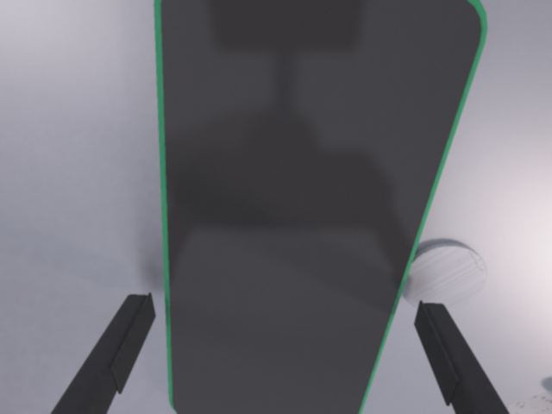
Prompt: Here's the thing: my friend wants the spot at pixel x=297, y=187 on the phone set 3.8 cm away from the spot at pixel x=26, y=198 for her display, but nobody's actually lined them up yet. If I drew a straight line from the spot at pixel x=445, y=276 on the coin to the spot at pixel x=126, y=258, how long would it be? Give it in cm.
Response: Measured in 3D, the distance from the spot at pixel x=445, y=276 on the coin to the spot at pixel x=126, y=258 is 9.9 cm.

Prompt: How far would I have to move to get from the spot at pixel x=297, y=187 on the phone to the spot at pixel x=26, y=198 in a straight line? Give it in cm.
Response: In the real scene, the spot at pixel x=297, y=187 on the phone and the spot at pixel x=26, y=198 are separated by 7.9 cm, point to point.

